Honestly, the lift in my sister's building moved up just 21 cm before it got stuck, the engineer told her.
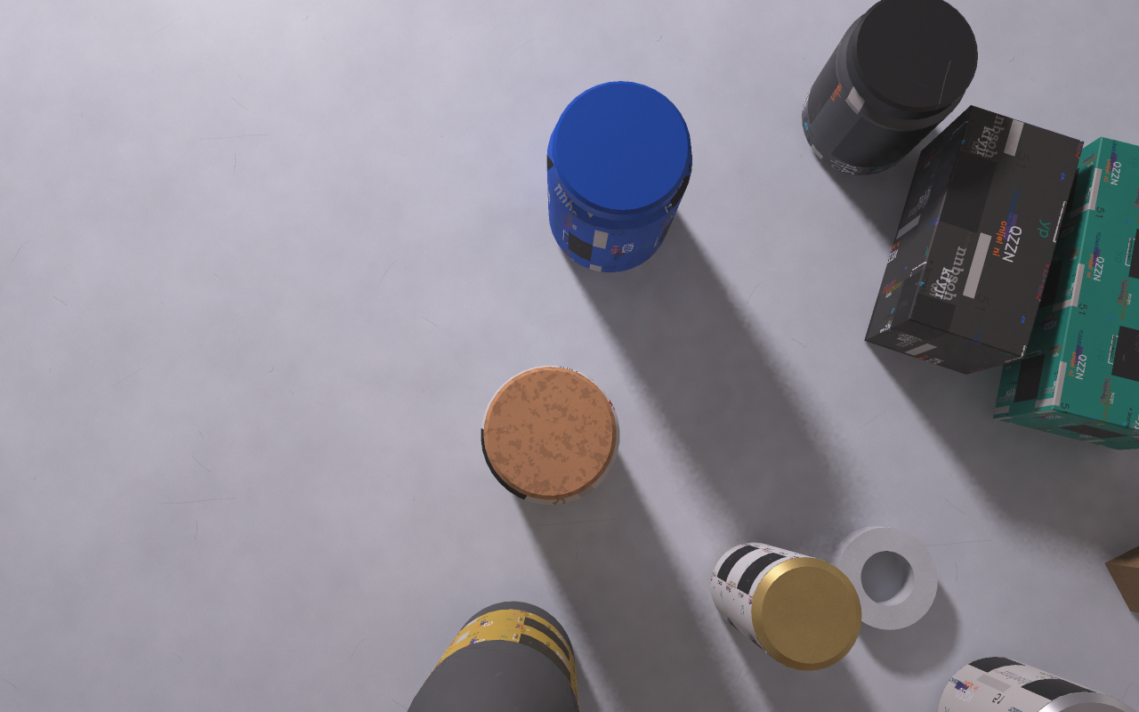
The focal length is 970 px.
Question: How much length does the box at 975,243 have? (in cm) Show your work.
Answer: Depth ≈ 57.1 cm
Opposite edges: (939, 365), (1013, 119)
Size in the image = sqrt((1013 - 939)^2 + (365 - 119)^2) = 257 px
True size = depth * size in the image / focal length = 57.1 * 257 / 970 = 15.1 cm
